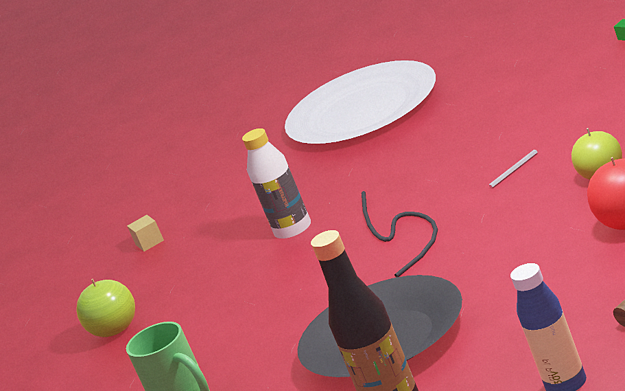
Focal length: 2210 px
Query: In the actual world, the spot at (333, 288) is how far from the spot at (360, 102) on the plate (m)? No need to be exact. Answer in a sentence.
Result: The direct distance between the spot at (360, 102) on the plate and the spot at (333, 288) works out to 0.9 metres.
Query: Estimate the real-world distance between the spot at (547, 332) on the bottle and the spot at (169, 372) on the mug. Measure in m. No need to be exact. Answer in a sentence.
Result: The vector from the spot at (547, 332) on the bottle to the spot at (169, 372) on the mug has a length of 0.5 metres.
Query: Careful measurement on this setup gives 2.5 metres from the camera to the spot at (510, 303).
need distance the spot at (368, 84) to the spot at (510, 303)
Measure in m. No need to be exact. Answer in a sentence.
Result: Measured in 3D, the distance from the spot at (368, 84) to the spot at (510, 303) is 0.7 metres.
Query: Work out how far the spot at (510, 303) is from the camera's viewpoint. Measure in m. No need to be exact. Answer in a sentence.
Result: The spot at (510, 303) has a depth from the camera of 2.5 metres.
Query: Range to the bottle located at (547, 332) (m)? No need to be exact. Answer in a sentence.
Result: The camera depth at the bottle located at (547, 332) is 2.3 metres.
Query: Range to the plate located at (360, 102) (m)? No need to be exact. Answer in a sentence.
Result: The plate located at (360, 102) has a depth from the camera of 3.1 metres.
